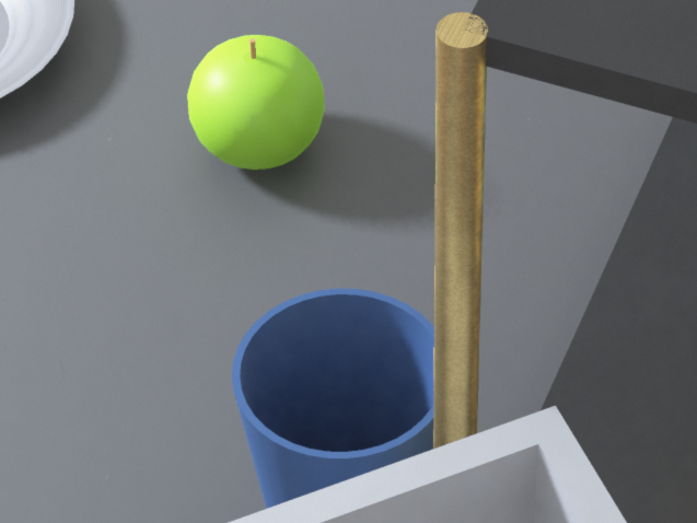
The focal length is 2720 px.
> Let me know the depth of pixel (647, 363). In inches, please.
44.3 in
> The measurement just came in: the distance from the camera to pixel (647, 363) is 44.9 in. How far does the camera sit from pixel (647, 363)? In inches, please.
44.9 in
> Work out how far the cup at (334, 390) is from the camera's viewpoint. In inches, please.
42.6 in
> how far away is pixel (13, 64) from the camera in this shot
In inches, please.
49.9 in
